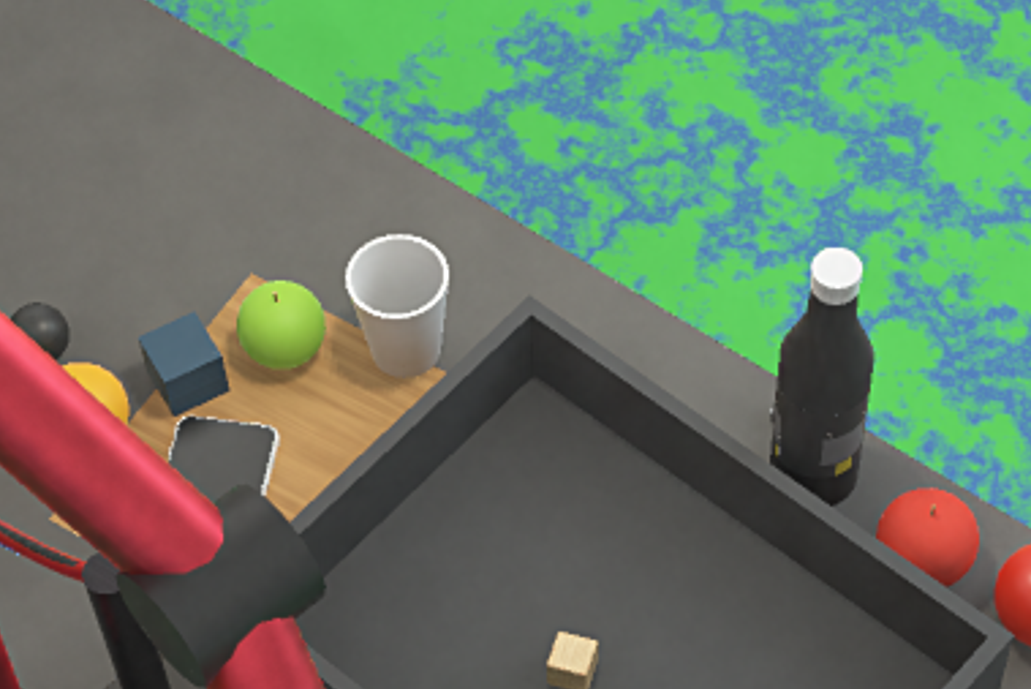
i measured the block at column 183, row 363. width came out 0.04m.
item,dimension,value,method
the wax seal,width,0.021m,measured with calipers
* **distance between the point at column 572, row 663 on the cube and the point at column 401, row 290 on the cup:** 0.27m
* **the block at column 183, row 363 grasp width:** 0.04m
